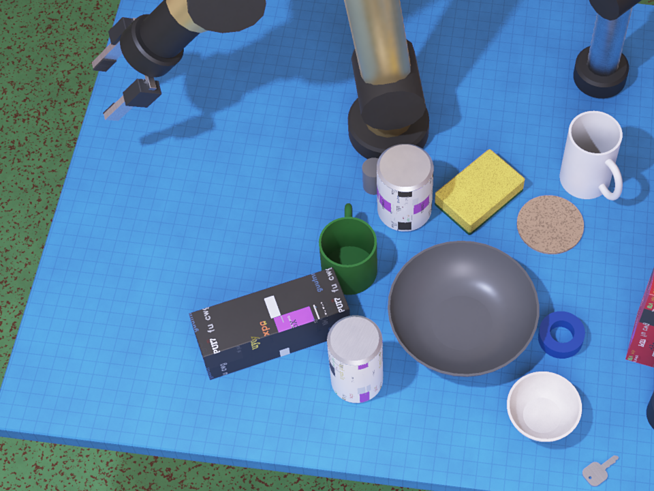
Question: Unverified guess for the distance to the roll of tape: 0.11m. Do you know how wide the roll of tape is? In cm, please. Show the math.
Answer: Distance from the camera ≈ 168.1 cm
Edges: (539, 329), (583, 340)
Span in pixels = √((583 − 539)² + (340 − 329)²) = 45 px
Focal length ≈ 1310 px
Physical span = distance from the camera × span in pixels / focal length = 168.1 × 45 / 1310 = 5.8 cm
